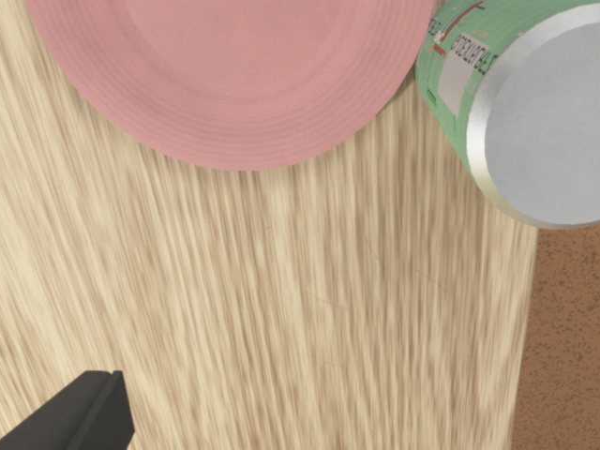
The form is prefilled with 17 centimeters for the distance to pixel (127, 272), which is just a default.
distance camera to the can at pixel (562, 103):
14 centimeters
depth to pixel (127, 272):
32 centimeters
